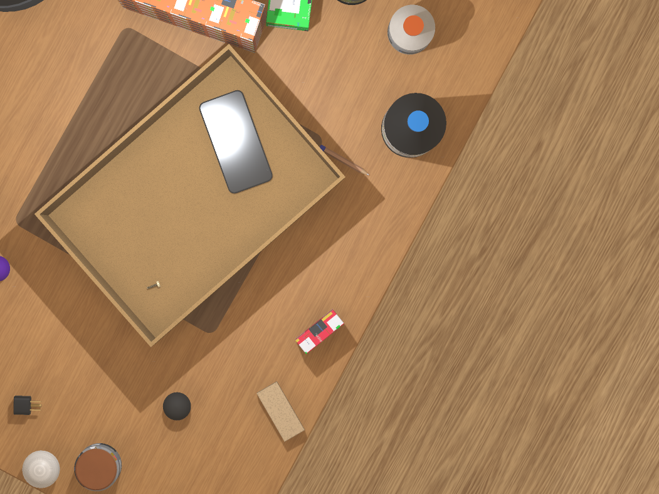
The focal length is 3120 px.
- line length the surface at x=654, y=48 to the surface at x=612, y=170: 0.2 m
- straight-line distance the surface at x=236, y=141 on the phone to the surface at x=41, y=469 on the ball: 0.6 m
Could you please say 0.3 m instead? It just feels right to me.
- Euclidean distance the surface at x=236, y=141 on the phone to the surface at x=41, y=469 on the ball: 0.6 m
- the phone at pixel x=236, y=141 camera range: 4.7 m
